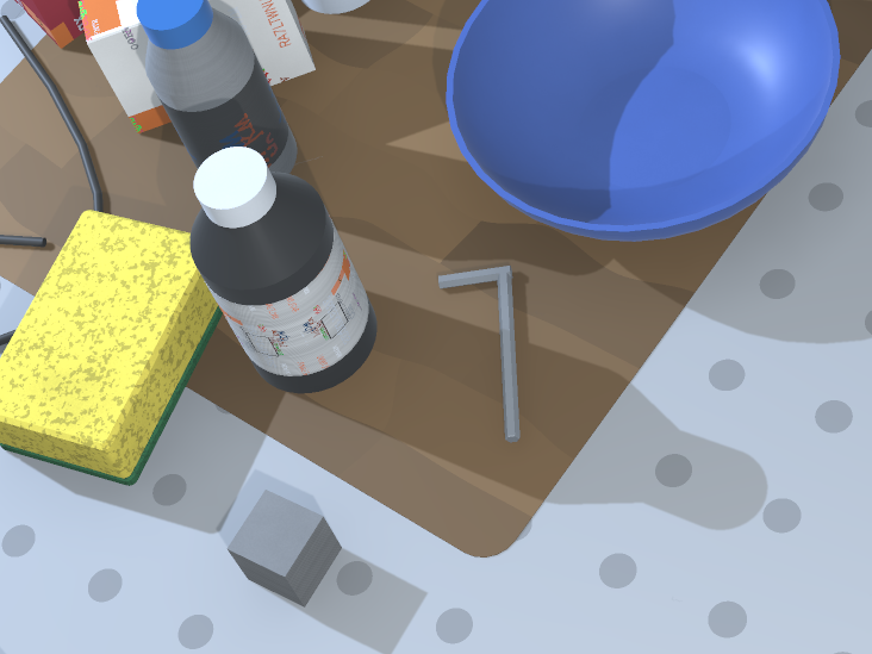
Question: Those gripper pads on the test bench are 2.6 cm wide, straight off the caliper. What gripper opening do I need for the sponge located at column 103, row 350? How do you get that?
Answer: Depth ~ 91.4 cm
Endpoints: (30, 307), (185, 386)
Size in the image = sqrt((185 - 30)**2 + (386 - 307)**2) = 174 px
Focal length ~ 2120 px
Physical size = depth * size in the image / focal length = 91.4 * 174 / 2120 = 7.5 cm
